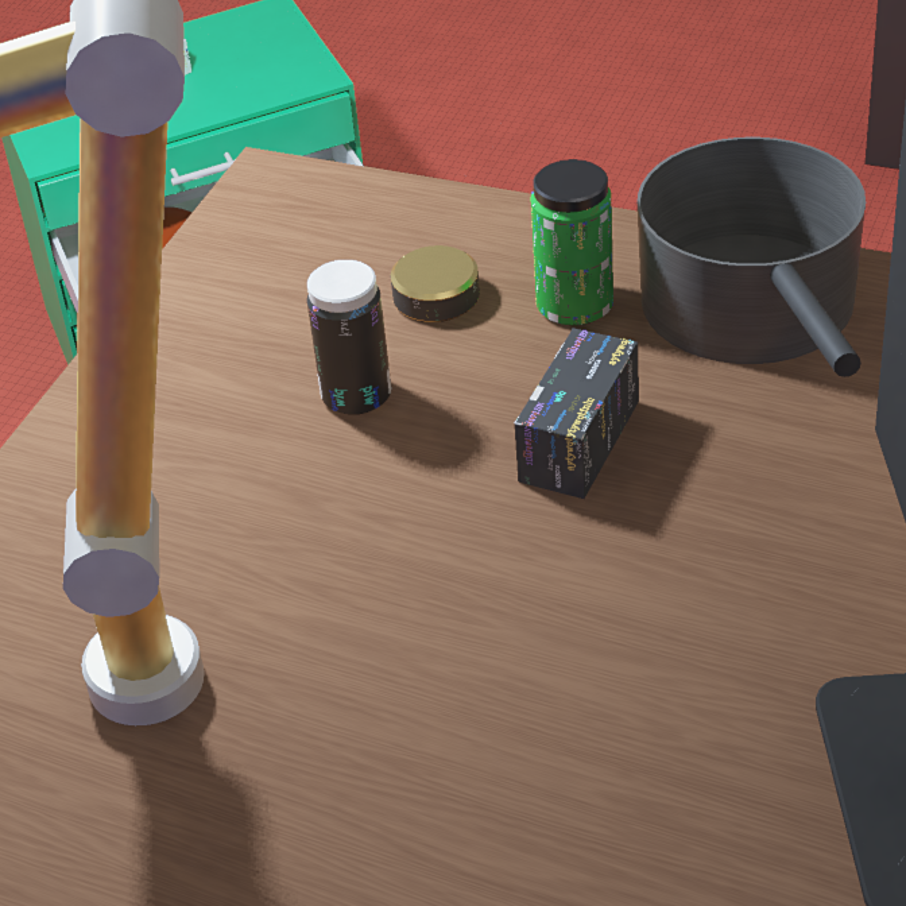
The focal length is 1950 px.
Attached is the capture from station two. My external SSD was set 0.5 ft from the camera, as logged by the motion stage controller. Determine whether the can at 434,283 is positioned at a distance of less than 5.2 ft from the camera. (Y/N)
N
